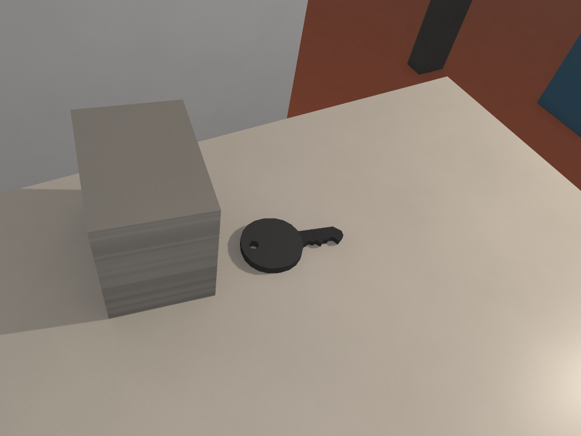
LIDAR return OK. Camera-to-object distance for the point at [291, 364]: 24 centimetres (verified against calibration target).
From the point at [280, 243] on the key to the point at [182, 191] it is 8 centimetres.
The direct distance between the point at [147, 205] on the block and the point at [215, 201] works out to 3 centimetres.
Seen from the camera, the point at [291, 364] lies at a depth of 24 centimetres.
